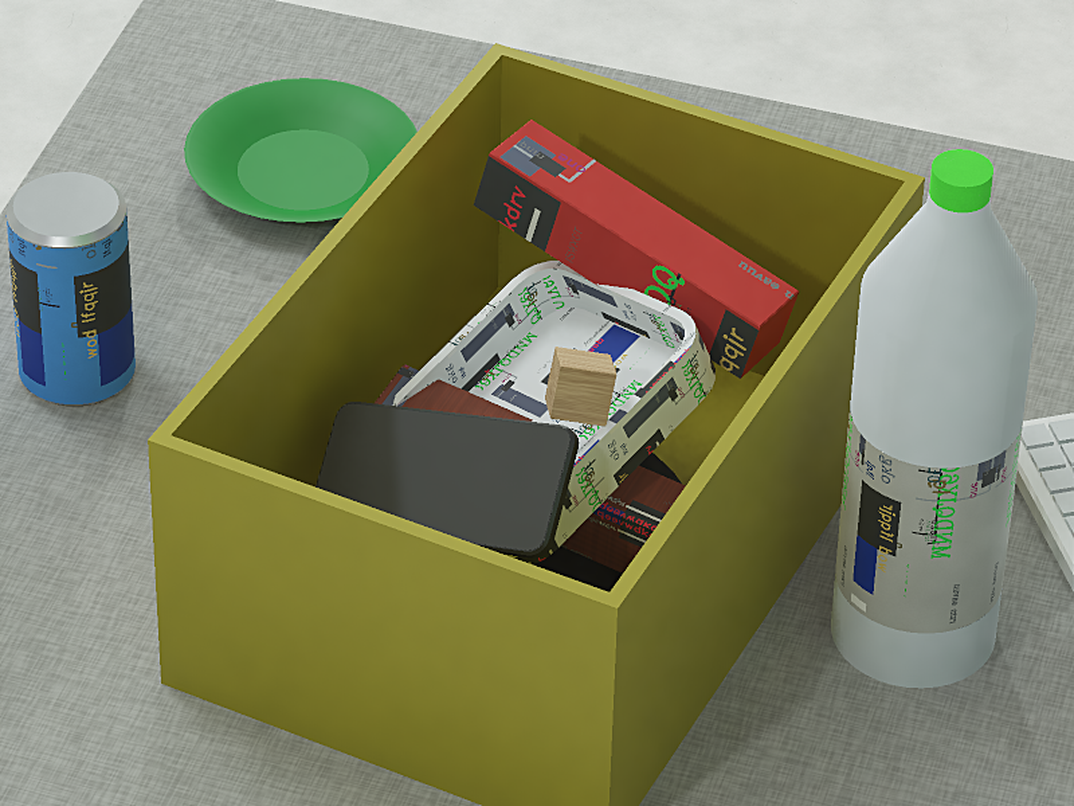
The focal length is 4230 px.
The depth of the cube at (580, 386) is 2.18 meters.
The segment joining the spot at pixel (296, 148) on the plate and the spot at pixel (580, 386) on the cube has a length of 0.44 meters.
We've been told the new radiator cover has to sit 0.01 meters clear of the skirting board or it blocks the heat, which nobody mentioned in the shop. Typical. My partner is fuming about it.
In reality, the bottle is 0.09 meters wide.
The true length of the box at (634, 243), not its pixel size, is 0.18 meters.
